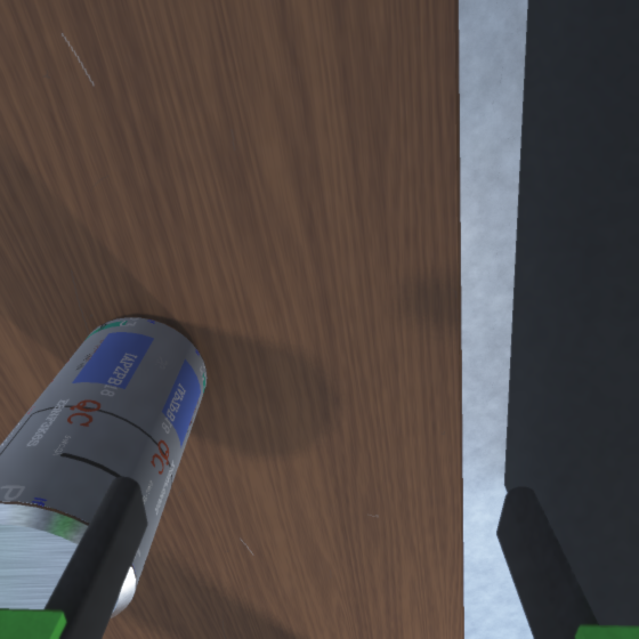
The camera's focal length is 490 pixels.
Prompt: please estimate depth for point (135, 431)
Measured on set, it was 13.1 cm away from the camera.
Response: 13.1 cm

